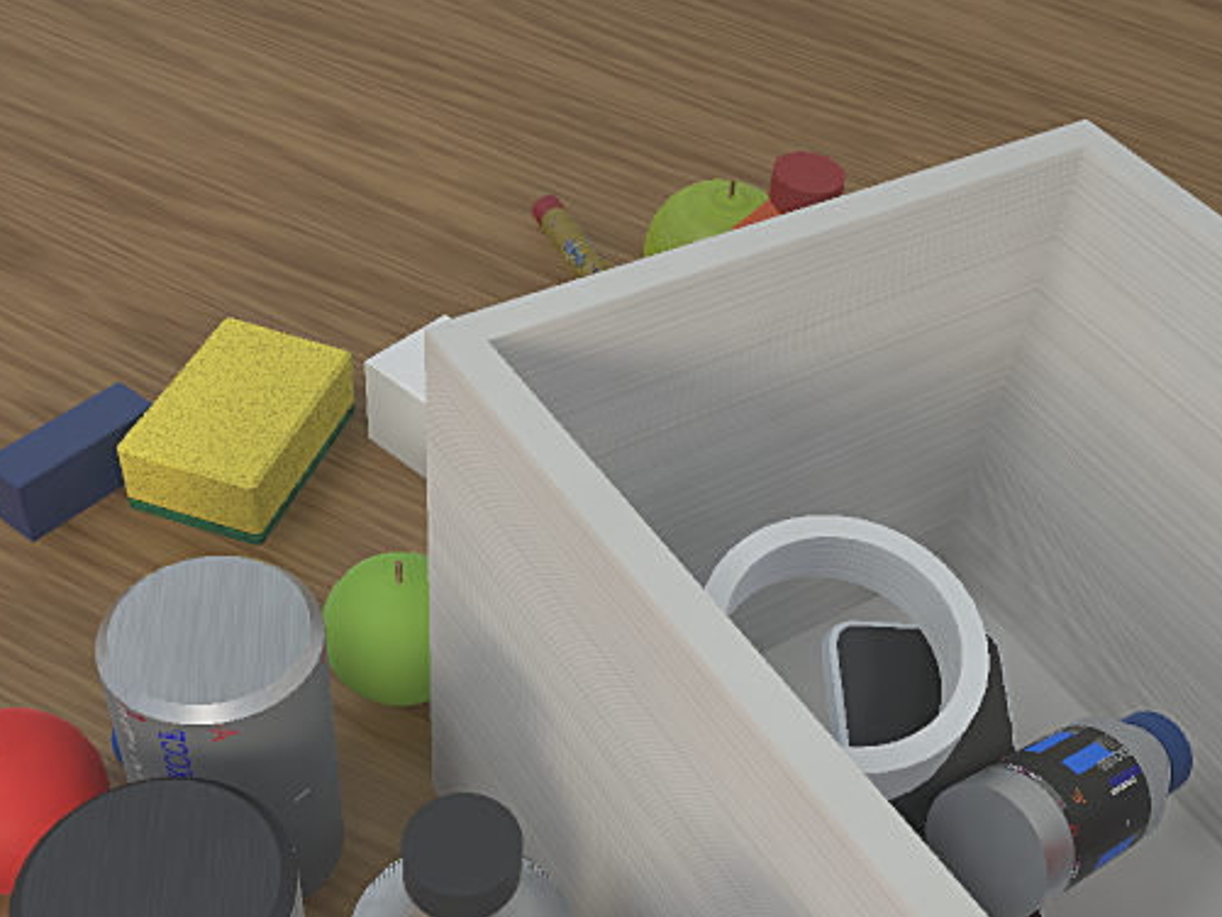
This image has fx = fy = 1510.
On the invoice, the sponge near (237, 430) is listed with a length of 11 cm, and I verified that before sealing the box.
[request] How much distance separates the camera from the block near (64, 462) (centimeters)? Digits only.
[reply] 68.8
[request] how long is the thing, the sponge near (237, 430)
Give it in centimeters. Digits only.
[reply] 11
